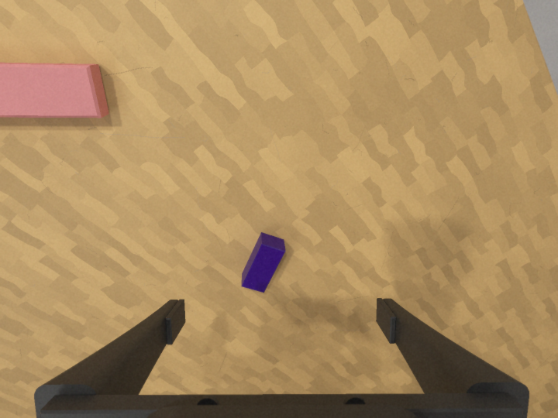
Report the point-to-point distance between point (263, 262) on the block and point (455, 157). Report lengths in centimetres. 15.4 cm.
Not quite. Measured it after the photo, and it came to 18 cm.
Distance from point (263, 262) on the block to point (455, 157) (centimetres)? 18 cm.
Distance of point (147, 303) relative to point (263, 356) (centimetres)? 13.9 cm.
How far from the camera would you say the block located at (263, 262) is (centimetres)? 27.4 cm.
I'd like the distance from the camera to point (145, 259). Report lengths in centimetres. 28.7 cm.
